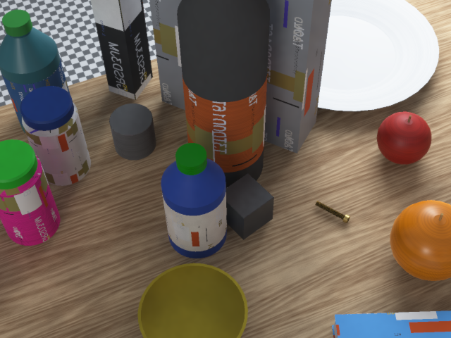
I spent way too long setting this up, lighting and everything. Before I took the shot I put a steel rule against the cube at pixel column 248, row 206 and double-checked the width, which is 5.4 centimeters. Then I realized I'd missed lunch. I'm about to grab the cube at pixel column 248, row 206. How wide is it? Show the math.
Actual size ~ 5.4 cm, as given
So the width is 5.4 cm.
